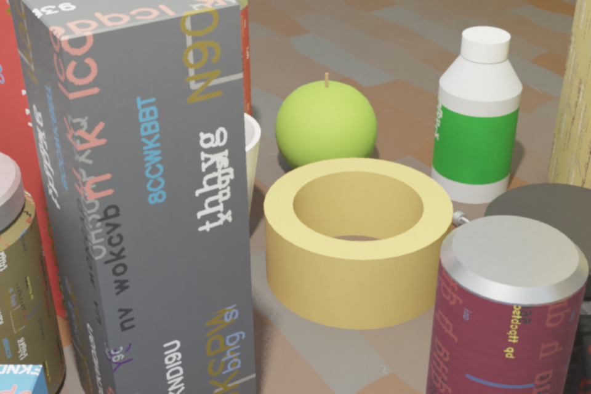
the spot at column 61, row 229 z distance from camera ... 37cm.
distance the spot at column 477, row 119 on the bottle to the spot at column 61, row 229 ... 29.3cm.
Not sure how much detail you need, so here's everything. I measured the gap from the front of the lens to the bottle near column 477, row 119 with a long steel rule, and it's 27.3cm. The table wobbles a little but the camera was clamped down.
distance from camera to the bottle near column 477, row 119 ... 27.3cm.
